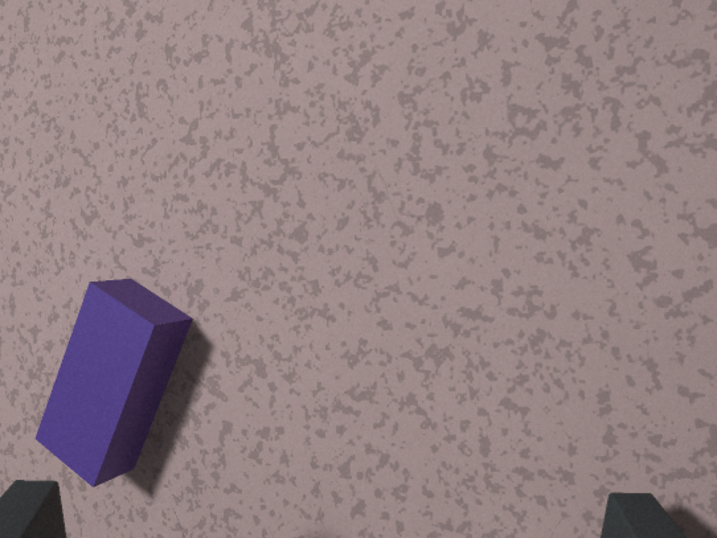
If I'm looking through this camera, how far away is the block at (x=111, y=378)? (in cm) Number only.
16.7
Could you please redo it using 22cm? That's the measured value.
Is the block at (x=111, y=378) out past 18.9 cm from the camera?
Yes.
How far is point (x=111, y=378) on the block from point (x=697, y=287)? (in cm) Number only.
17.7
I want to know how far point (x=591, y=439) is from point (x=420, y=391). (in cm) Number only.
4.8
